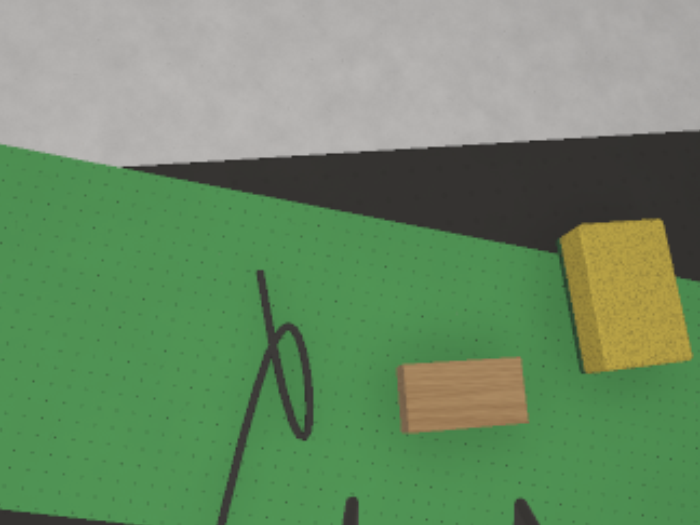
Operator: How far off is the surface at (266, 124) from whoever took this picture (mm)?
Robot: 1095 mm
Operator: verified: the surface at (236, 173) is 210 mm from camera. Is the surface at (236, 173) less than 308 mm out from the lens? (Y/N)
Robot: Y
